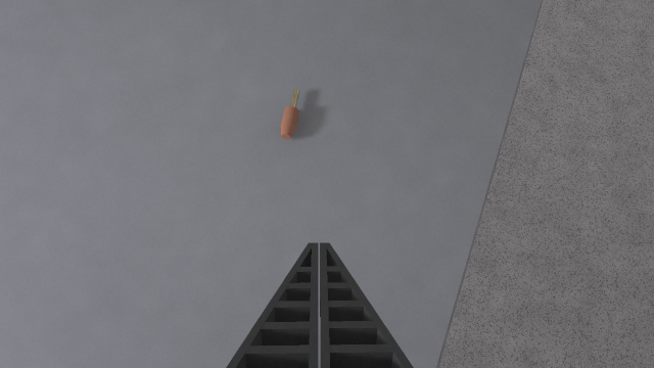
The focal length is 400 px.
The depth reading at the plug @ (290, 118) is 27 centimeters.
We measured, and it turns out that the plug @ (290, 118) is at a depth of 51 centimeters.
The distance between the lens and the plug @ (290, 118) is 51 centimeters.
